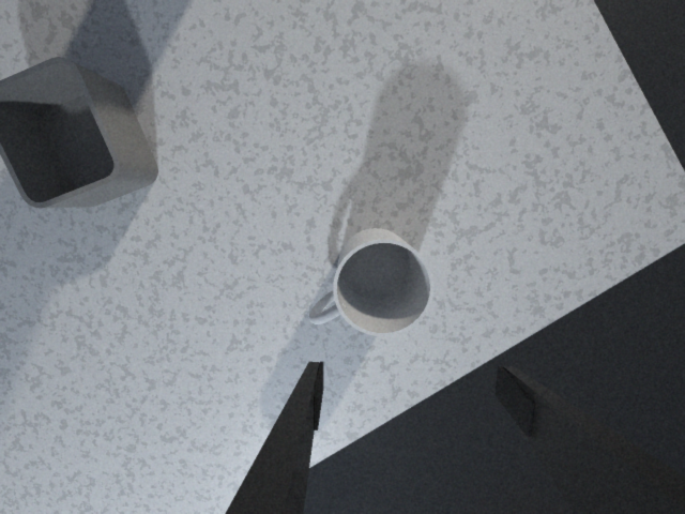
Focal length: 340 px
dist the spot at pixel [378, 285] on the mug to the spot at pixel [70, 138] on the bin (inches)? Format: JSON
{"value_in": 14}
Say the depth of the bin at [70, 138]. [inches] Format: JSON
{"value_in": 14}
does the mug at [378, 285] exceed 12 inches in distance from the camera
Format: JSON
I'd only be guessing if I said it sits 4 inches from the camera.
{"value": true}
